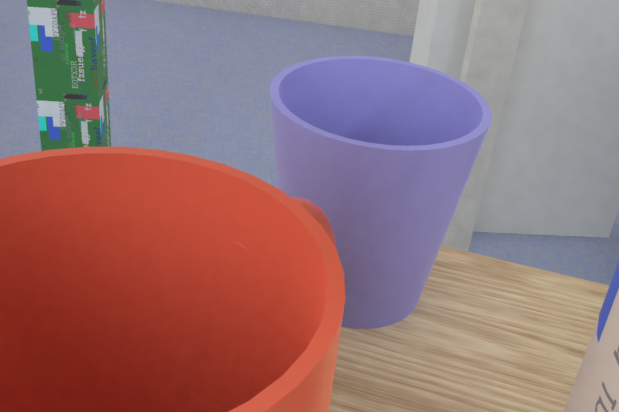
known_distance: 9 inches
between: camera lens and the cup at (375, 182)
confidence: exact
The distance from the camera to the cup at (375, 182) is 9 inches.
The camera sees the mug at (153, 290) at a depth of 7 inches.
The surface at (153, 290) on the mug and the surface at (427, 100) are 5 inches apart.
